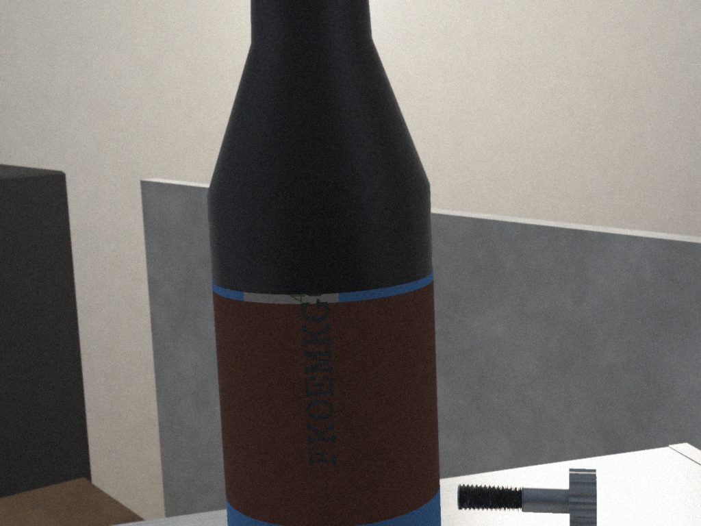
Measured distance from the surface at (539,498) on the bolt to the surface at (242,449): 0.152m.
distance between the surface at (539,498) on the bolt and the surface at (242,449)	0.152m
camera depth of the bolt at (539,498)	0.399m
